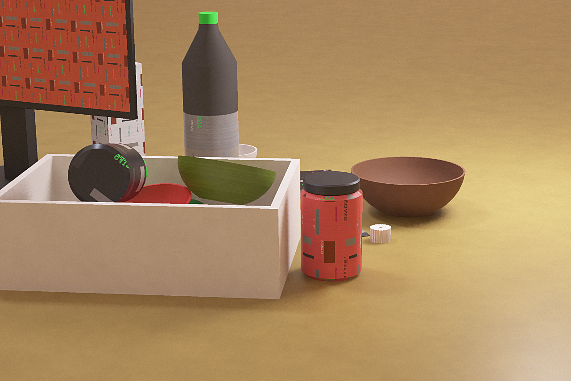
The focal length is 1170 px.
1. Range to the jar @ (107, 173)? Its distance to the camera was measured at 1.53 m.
1.53 m
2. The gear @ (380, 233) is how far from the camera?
About 1.71 m
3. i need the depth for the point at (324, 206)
About 1.52 m
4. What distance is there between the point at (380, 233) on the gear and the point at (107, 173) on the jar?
About 0.42 m
